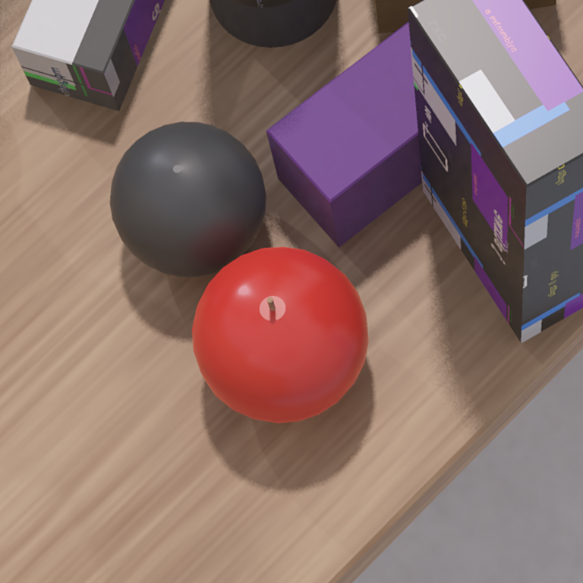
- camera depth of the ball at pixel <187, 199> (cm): 87.4
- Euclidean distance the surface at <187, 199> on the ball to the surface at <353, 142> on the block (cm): 7.4
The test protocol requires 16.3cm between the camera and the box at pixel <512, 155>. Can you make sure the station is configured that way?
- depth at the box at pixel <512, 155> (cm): 75.1
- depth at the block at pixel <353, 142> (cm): 89
